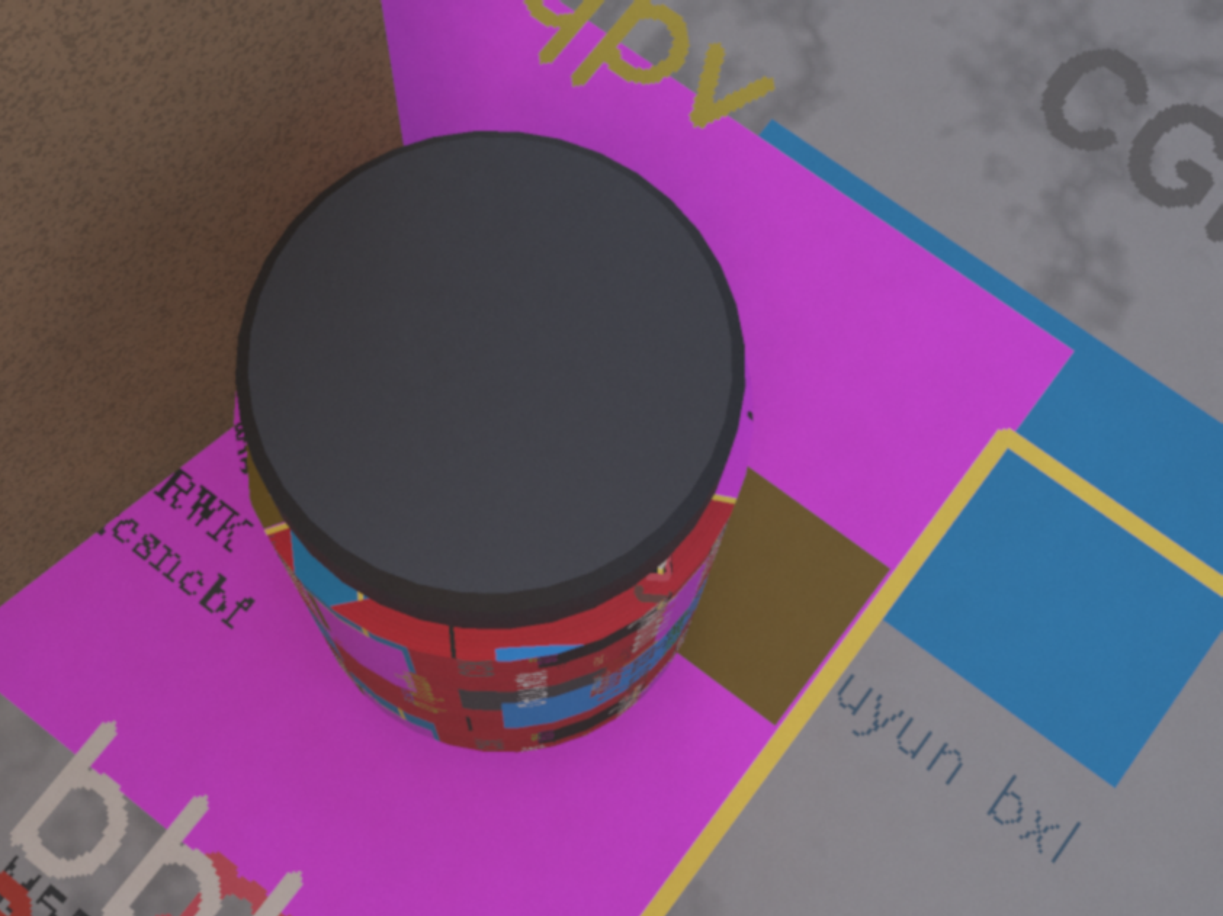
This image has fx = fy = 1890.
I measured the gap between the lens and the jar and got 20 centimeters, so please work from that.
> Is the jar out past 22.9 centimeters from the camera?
No.
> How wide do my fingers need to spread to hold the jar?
5.8 centimeters.
